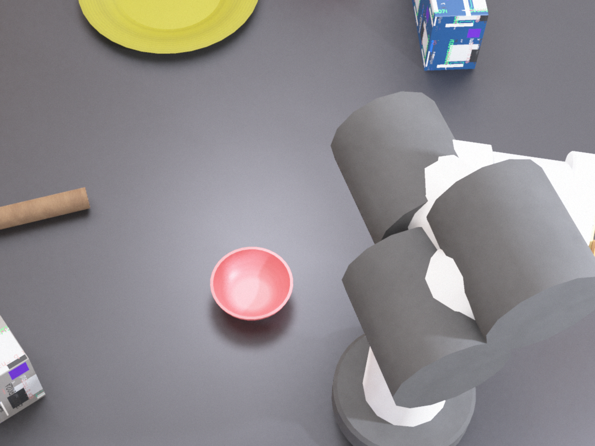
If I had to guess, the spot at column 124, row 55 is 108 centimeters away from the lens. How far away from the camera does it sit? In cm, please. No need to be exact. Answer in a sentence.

The camera depth at the spot at column 124, row 55 is 131 centimeters.

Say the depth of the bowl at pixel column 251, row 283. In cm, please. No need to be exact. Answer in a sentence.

The camera sees the bowl at pixel column 251, row 283 at a depth of 113 centimeters.

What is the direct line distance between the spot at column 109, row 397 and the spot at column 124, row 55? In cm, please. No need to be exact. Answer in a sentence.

The spot at column 109, row 397 and the spot at column 124, row 55 are 46 centimeters apart.

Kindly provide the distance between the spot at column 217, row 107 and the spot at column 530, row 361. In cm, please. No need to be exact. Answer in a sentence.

As the crow flies, the spot at column 217, row 107 to the spot at column 530, row 361 is 48 centimeters.

